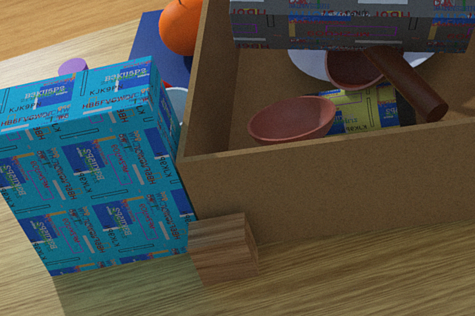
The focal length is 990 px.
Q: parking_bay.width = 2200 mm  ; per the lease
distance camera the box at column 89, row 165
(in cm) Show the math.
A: Physical span ≈ 17.3 cm
Endpoints: (0, 191), (177, 152)
Apparent span = √((177 − 0)² + (191 − 152)²) = 181 px
Depth = focal length × physical span ÷ apparent span = 990 × 17.3 ÷ 181 = 94.6 cm
